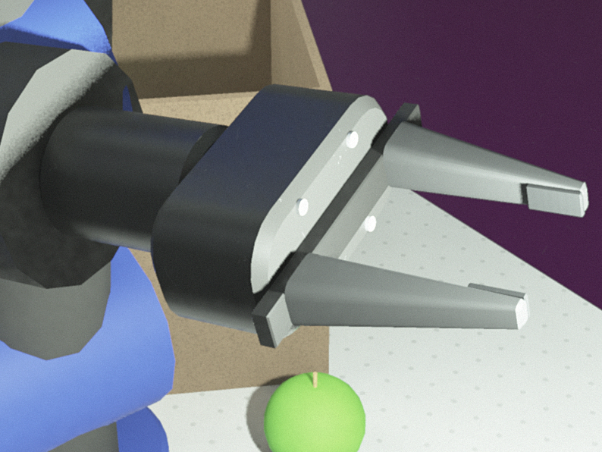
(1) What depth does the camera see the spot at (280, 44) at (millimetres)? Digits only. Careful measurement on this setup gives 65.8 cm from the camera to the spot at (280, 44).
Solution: 658
